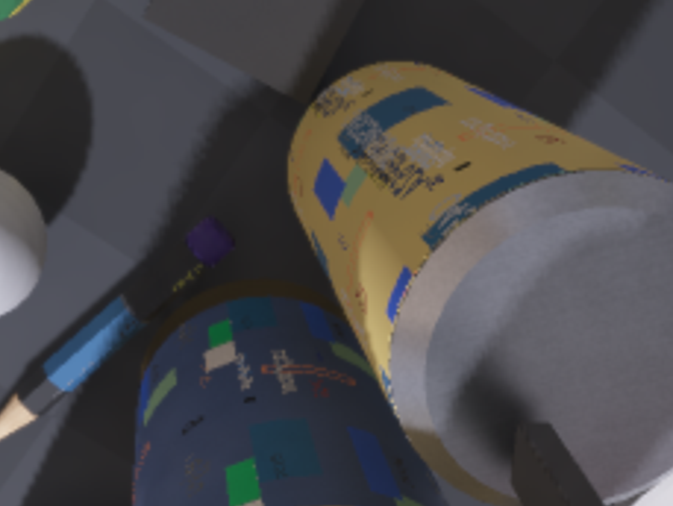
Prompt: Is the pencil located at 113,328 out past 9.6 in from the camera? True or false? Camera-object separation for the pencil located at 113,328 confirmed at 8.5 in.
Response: false

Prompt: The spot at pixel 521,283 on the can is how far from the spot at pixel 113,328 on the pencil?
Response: I get 4.7 in.

